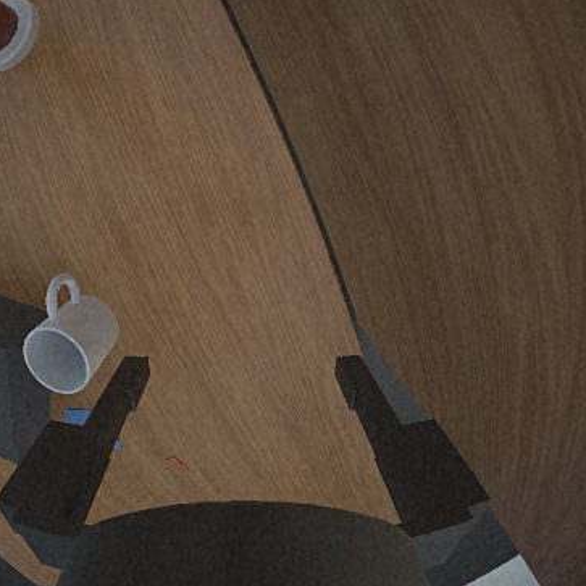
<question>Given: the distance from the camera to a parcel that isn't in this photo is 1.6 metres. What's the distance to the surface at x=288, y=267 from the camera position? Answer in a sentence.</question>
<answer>The camera is separated from the surface at x=288, y=267 by 0.354 metres.</answer>
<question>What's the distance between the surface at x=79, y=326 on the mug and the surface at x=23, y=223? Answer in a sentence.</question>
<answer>The straight-line distance between the surface at x=79, y=326 on the mug and the surface at x=23, y=223 is 0.142 metres.</answer>
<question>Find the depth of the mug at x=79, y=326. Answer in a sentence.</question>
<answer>The distance between the lens and the mug at x=79, y=326 is 0.279 metres.</answer>
